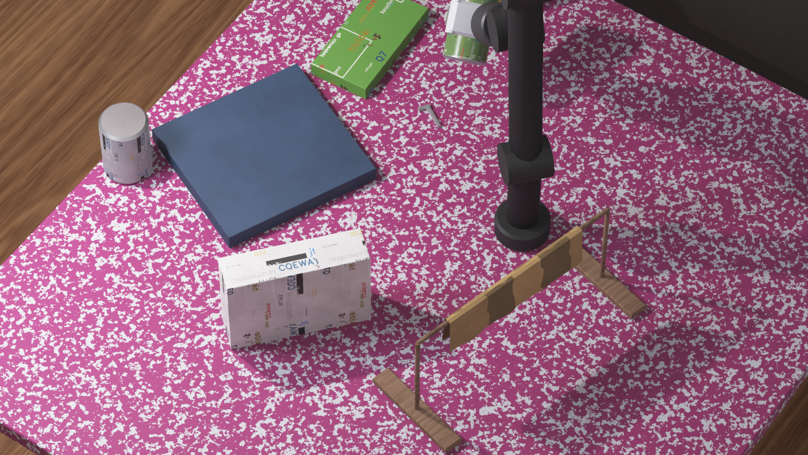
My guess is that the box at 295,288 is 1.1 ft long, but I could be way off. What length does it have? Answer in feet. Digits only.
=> 0.7
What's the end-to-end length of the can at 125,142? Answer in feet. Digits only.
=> 0.4
